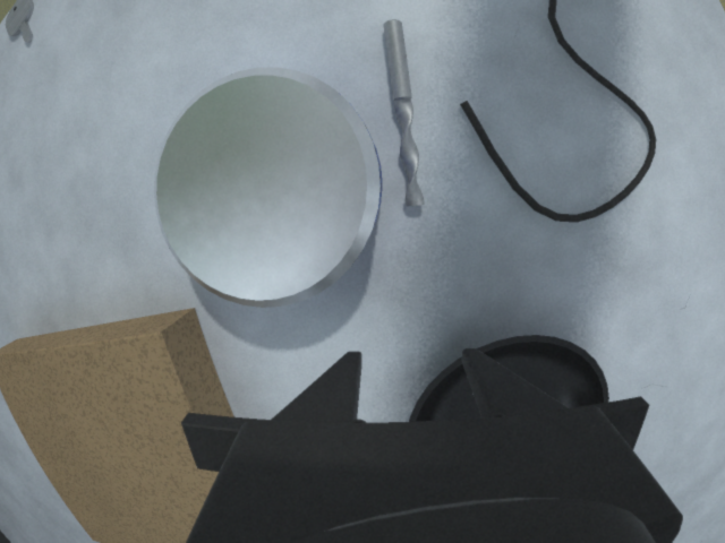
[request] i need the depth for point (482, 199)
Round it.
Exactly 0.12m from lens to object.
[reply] 0.12m
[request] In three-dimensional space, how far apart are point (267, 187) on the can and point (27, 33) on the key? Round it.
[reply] around 0.17m
